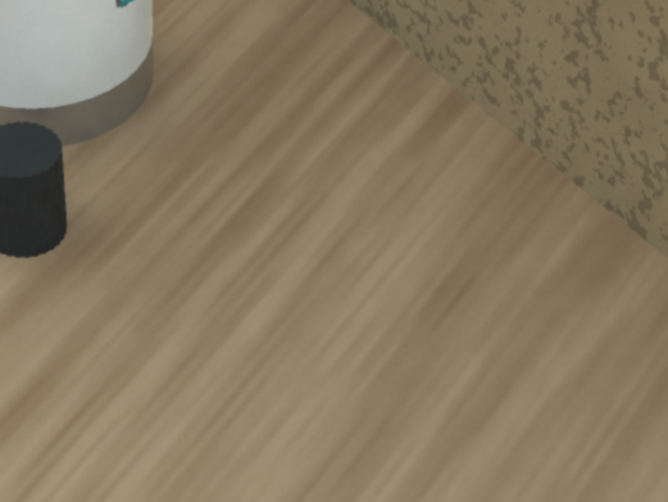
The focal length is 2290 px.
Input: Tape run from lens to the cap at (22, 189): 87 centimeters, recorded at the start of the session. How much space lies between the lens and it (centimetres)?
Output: 87
